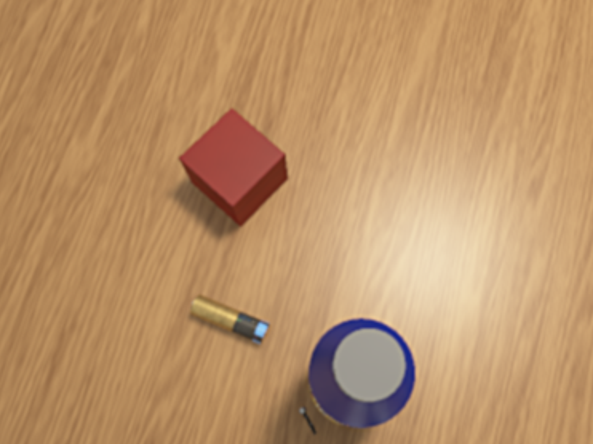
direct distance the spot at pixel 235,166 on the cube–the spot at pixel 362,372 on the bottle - 7.3 inches
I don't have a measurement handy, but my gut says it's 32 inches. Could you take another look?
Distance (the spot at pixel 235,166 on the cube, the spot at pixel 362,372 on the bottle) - 7.3 inches
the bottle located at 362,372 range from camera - 11 inches
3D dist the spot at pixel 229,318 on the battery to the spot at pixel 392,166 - 6.1 inches
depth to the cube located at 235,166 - 16.7 inches
